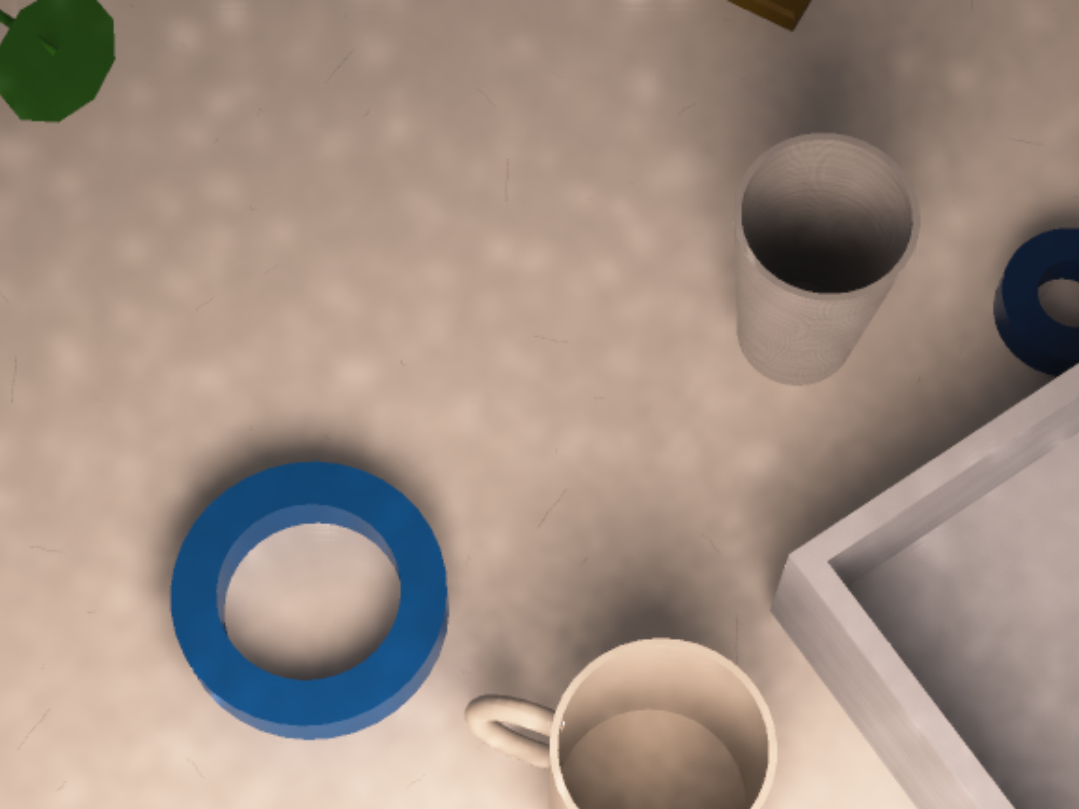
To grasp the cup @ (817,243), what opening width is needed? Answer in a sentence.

The width across the cup @ (817,243) works out to 7.1 cm.

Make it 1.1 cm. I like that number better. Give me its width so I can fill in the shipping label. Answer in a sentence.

Measured across, the cup @ (817,243) comes to 7.1 cm.

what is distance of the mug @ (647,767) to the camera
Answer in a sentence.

The range from the camera to the mug @ (647,767) is 89.6 cm.

